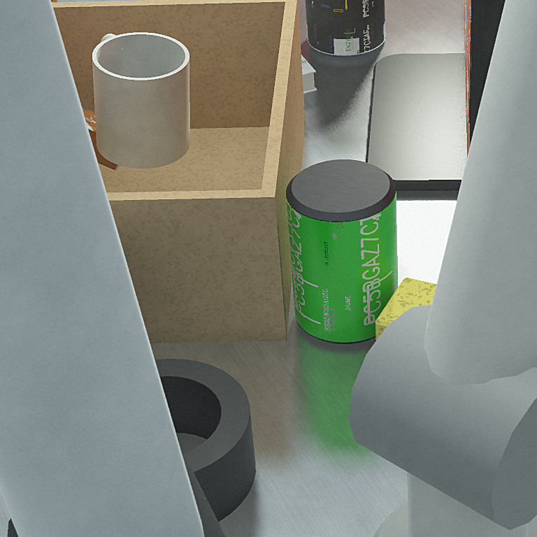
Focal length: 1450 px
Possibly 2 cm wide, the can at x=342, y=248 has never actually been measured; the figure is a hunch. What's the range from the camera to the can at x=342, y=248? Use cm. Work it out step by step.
Actual size ~ 7.2 cm
Opposite edges: (290, 253), (397, 250)
Size in pixels = sqrt((397 - 290)**2 + (253 - 250)**2) = 107 px
Depth = focal length * actual size / size in pixels = 1450 * 7.2 / 107 = 97.6 cm
